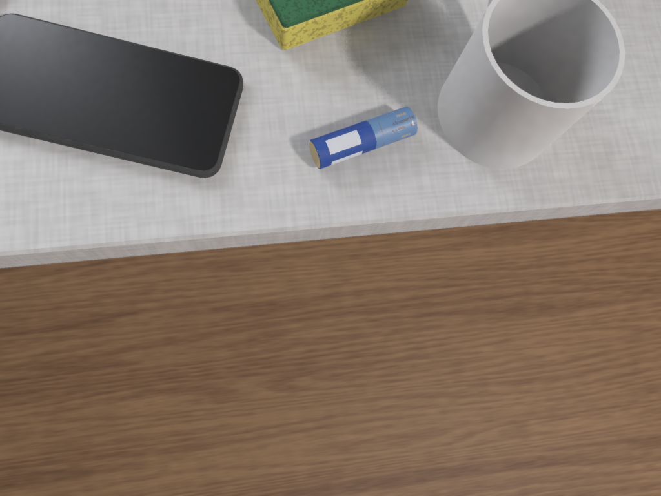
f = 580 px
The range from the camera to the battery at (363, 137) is 34.2 cm.
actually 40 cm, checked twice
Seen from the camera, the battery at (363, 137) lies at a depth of 40 cm.
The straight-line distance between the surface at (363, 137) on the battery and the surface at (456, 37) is 12.8 cm.
